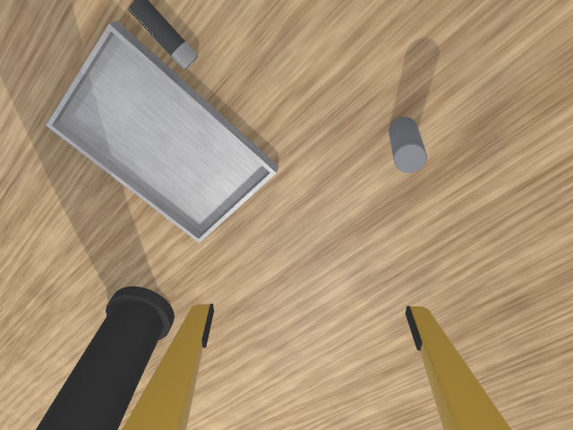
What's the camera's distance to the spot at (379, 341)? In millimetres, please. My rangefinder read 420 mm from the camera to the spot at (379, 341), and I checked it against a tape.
420 mm.
